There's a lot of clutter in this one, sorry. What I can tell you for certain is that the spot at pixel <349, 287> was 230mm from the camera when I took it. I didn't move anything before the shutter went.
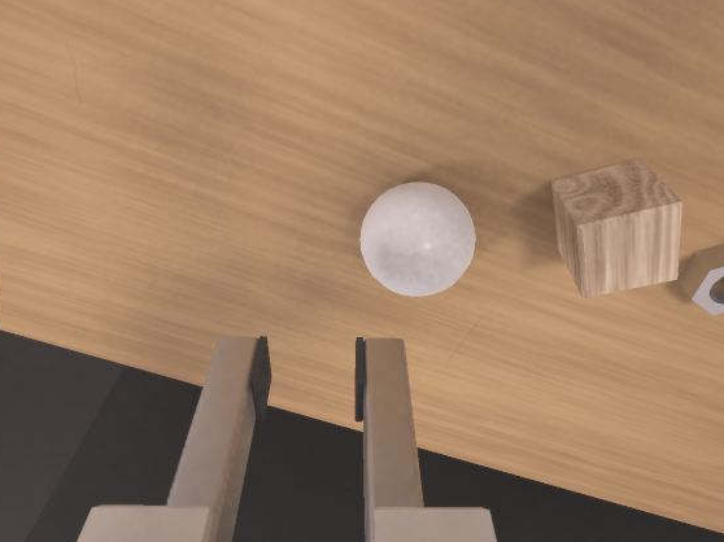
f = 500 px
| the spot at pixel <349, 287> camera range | 230mm |
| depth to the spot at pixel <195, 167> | 198mm |
